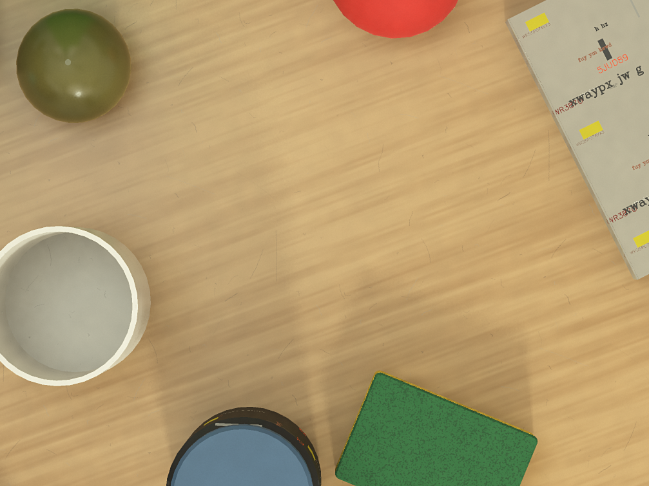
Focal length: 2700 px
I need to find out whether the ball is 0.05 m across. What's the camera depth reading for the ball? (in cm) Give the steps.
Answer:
Real size ~ 6.6 cm
Edges: (16, 65), (130, 65)
Size in the image = 130 - 16 = 114 px
Distance from the camera = focal length * real size / size in the image = 2700 * 6.6 / 114 = 156.3 cm
